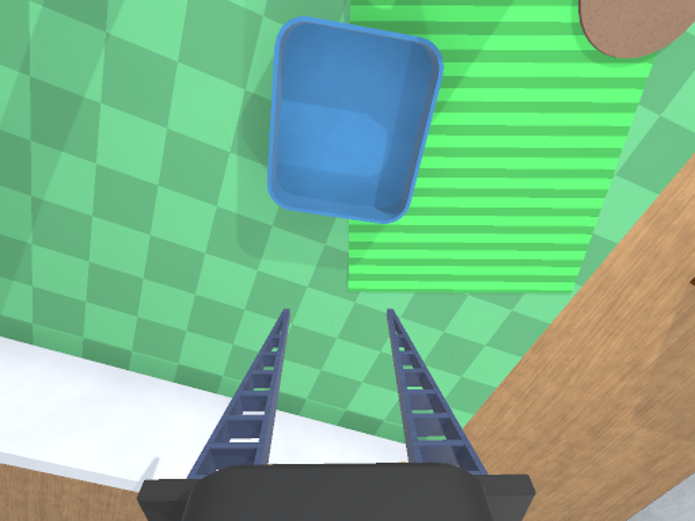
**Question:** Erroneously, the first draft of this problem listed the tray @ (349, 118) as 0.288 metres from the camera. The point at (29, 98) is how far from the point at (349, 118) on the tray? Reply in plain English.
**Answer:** About 0.28 metres.

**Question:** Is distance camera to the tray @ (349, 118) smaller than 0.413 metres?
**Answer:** yes

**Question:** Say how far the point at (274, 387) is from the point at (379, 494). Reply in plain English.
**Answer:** 0.065 metres or so.

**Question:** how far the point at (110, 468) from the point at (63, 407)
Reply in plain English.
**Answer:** Estimated: 0.094 metres.

